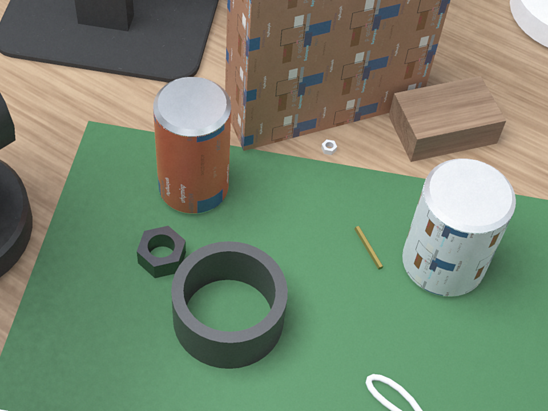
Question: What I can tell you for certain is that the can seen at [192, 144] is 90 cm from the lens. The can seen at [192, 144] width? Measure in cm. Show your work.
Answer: Depth ≈ 90.0 cm (from the question)
Endpoints: (155, 145), (229, 145)
Size in the image = 229 - 155 = 74 px
Focal length ≈ 960 px
Physical size = depth × size in the image / focal length = 90.0 × 74 / 960 = 6.9 cm
